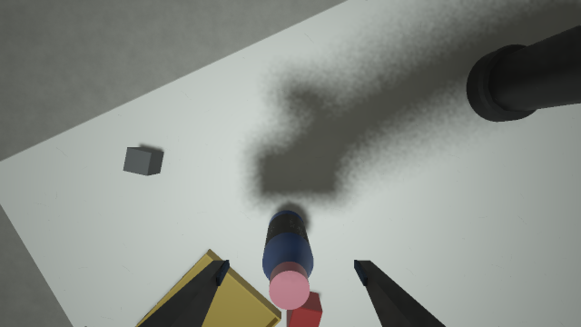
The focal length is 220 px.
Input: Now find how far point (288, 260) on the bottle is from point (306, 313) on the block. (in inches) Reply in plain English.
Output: It comes to 5.1 inches.
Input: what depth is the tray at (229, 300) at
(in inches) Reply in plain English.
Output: It's 11.3 inches away.
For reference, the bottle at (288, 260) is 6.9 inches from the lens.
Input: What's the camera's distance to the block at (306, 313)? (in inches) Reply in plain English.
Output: 10.1 inches.
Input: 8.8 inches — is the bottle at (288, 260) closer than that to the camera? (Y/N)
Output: Y
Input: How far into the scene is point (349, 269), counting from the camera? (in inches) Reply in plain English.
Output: 11.5 inches.
